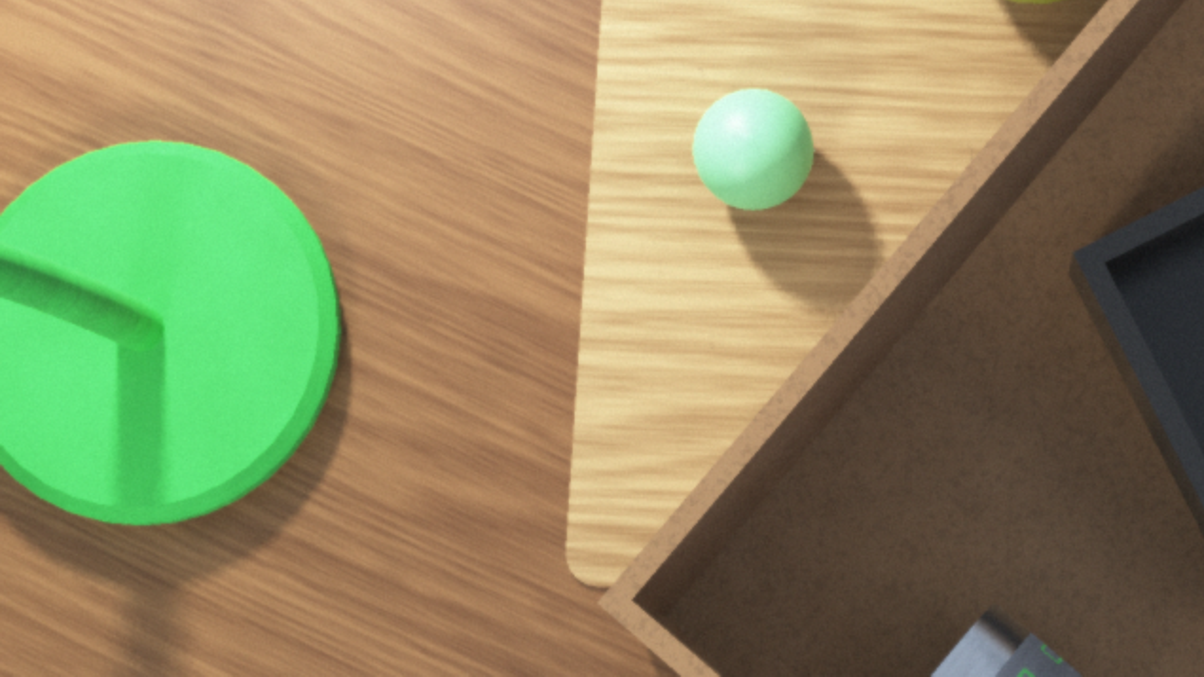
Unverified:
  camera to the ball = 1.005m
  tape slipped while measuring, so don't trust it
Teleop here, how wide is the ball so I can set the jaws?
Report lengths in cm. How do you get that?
Depth ≈ 110.6 cm
Edges: (711, 192), (795, 107)
Size in pixels = sqrt((795 - 711)^2 + (192 - 107)^2) = 120 px
Focal length ≈ 3390 px
Physical size = depth * size in pixels / focal length = 110.6 * 120 / 3390 = 3.9 cm
